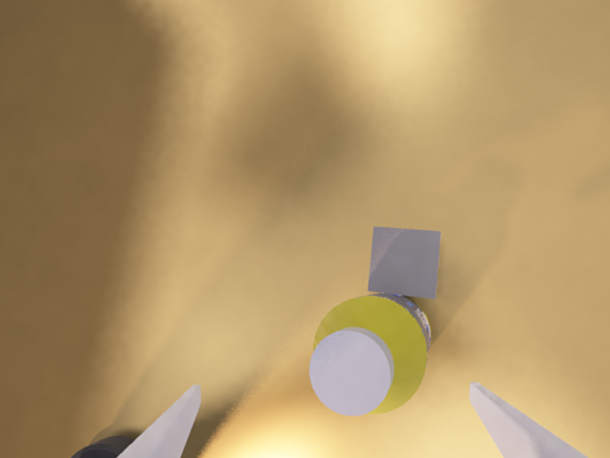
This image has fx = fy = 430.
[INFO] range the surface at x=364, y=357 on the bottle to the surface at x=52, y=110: 15 inches
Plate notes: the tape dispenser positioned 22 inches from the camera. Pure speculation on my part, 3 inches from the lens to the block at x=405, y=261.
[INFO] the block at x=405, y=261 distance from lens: 10 inches
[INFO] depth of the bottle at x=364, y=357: 6 inches
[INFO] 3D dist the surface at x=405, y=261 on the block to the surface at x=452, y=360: 3 inches
